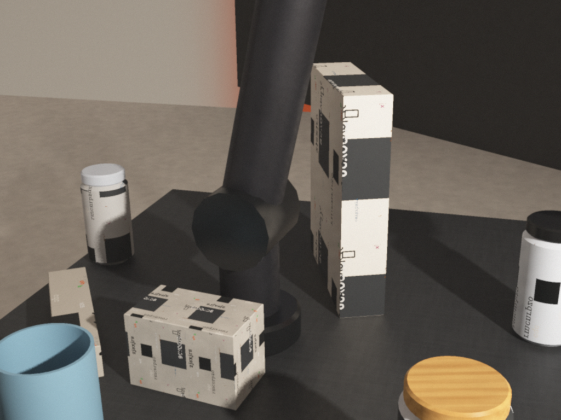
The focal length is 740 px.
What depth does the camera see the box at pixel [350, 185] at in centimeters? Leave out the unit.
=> 79
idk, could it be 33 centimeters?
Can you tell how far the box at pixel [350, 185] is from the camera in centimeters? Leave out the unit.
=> 79
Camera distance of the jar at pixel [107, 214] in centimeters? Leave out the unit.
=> 95.9
